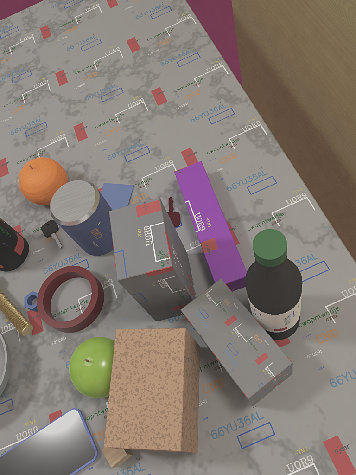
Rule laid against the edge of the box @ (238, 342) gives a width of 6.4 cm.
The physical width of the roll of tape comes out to 9.5 cm.
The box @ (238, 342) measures 6.4 cm across.
